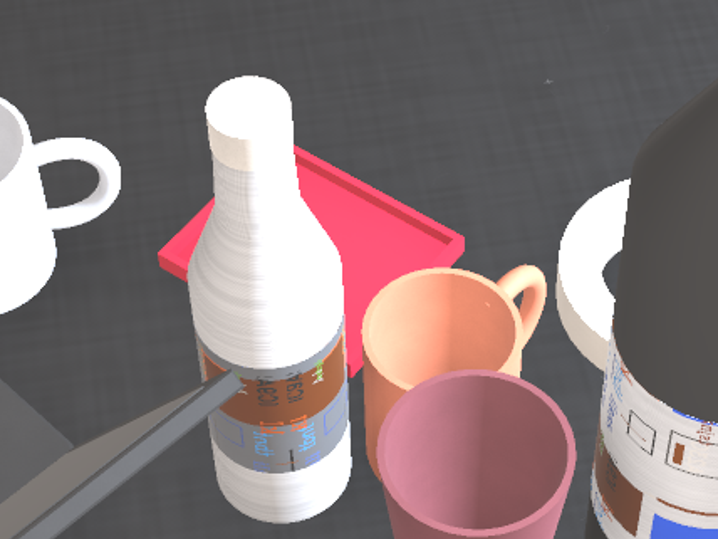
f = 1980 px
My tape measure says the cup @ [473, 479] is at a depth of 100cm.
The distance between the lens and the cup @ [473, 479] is 100cm.
